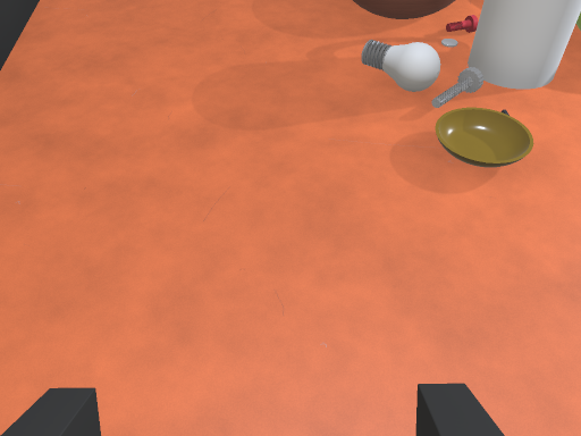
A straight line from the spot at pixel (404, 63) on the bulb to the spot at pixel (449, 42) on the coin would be 5.4 in long.
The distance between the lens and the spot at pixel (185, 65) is 21.2 in.
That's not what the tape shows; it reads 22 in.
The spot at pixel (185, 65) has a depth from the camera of 22 in.
